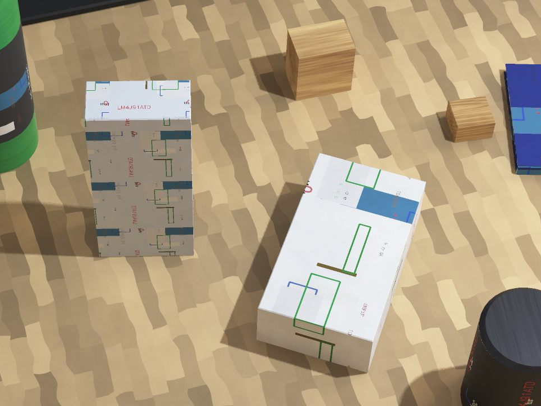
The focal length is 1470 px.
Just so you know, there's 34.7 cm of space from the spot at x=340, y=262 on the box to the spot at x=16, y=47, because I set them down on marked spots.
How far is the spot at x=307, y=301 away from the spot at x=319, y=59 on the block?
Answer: approx. 28.1 cm
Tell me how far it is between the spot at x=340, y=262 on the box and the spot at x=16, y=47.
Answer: 34.7 cm
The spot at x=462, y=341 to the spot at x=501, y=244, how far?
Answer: approx. 11.7 cm
